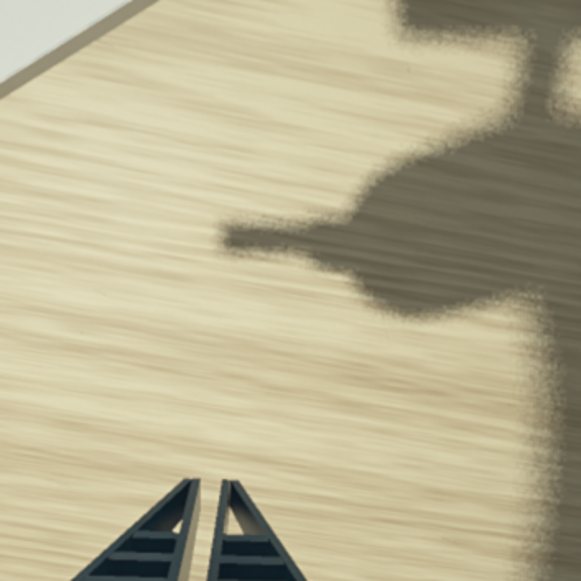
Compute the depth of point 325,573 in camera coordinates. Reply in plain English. I'd say 29.6 centimetres.
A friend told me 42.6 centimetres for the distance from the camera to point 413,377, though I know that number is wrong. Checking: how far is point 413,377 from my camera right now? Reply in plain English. It's about 26.7 centimetres away.
